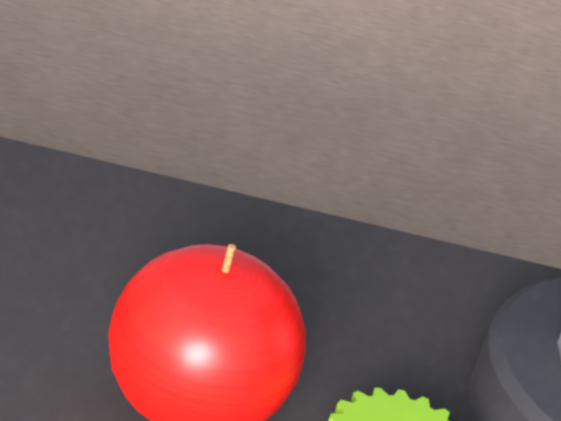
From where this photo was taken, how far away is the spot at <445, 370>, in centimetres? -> Roughly 67 centimeters
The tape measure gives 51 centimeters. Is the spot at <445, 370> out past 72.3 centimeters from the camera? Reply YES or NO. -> NO
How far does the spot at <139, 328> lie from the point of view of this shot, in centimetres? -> Roughly 43.9 centimeters
